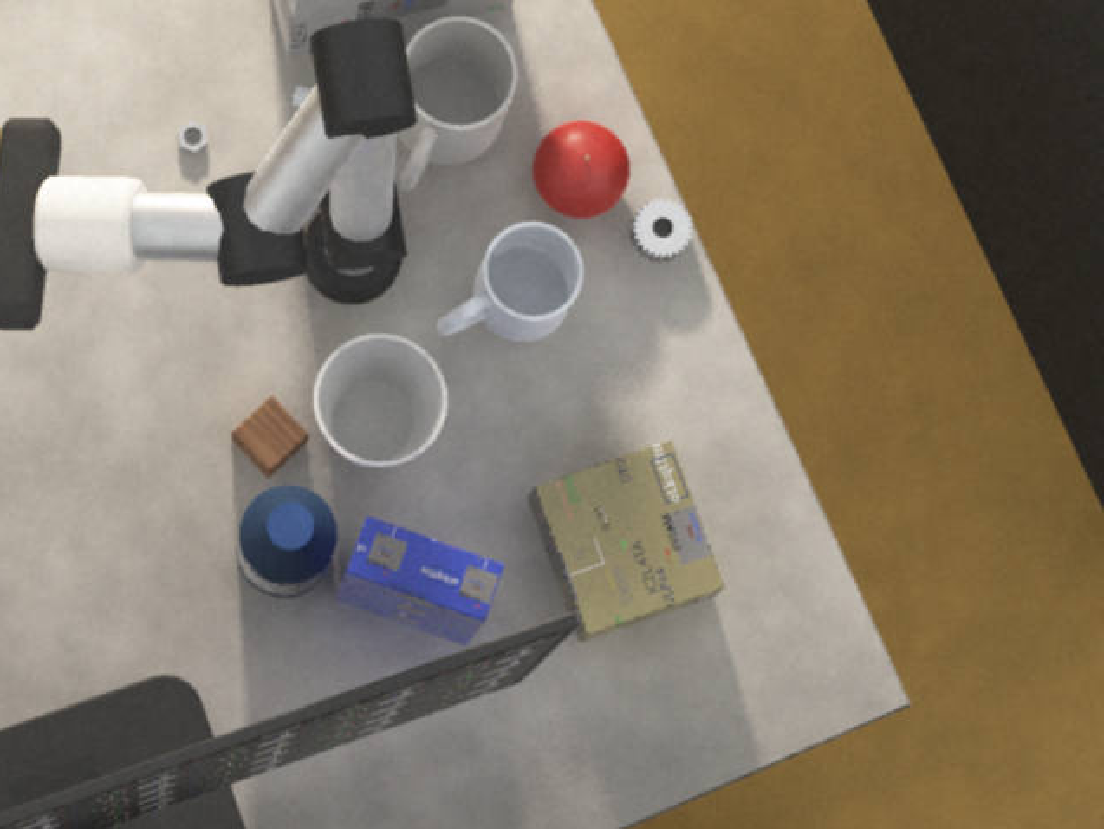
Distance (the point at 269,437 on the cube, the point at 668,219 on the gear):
31 centimetres.
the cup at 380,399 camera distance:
279 centimetres.
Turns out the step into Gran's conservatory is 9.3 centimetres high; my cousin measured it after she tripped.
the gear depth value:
280 centimetres.
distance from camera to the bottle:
264 centimetres.
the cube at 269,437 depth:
275 centimetres.
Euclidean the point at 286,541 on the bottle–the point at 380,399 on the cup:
19 centimetres.
